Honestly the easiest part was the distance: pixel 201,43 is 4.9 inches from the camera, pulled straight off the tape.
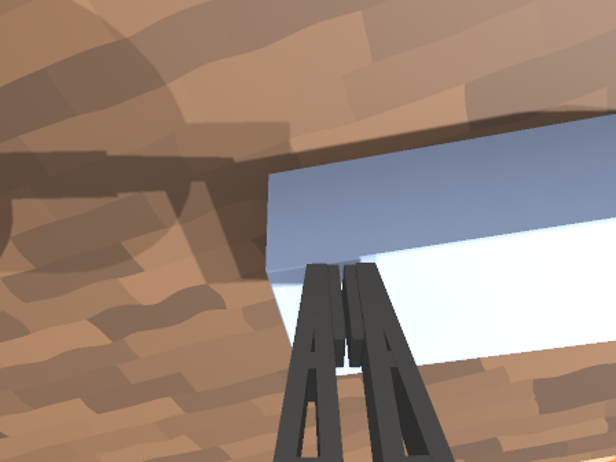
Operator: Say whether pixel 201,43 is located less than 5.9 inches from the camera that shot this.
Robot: yes
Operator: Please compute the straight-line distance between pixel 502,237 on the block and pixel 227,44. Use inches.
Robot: 2.8 inches
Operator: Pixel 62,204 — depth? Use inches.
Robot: 6 inches
